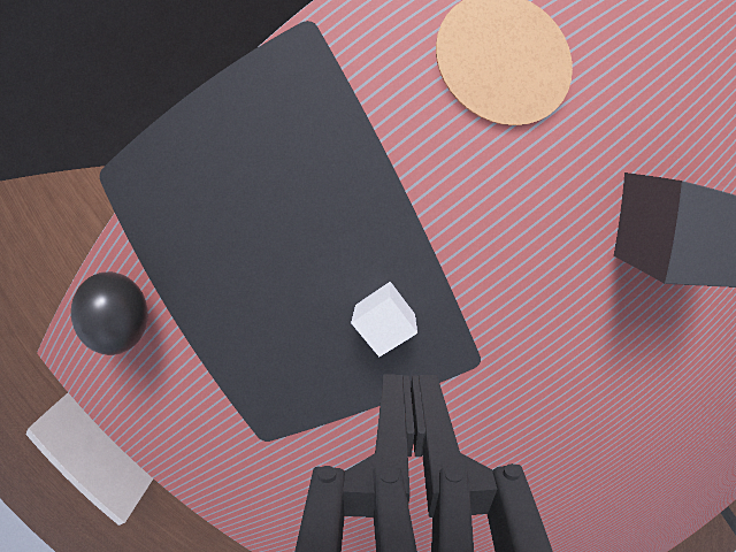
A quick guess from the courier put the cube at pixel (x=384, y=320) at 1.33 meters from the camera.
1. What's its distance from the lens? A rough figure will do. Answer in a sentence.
The camera is 0.25 meters from the cube at pixel (x=384, y=320).
